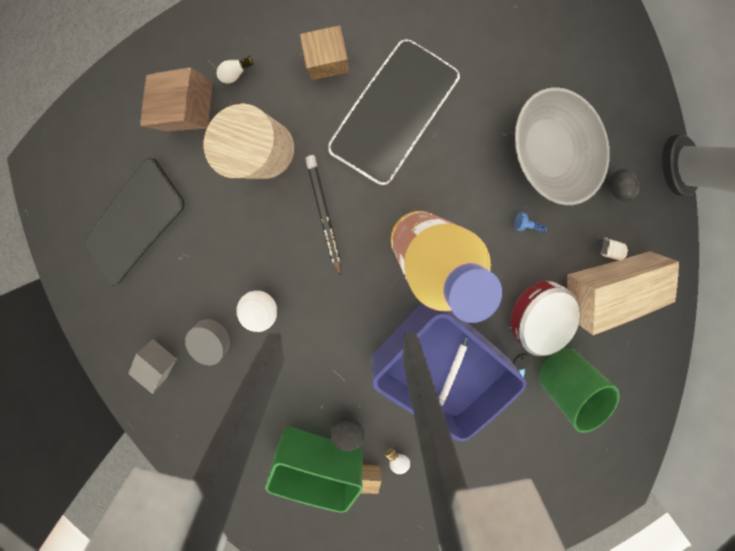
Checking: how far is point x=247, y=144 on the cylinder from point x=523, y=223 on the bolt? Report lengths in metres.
0.272
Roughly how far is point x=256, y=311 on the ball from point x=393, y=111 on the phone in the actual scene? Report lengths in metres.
0.237
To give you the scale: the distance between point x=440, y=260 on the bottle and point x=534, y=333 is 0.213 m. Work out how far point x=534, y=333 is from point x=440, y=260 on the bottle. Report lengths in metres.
0.213
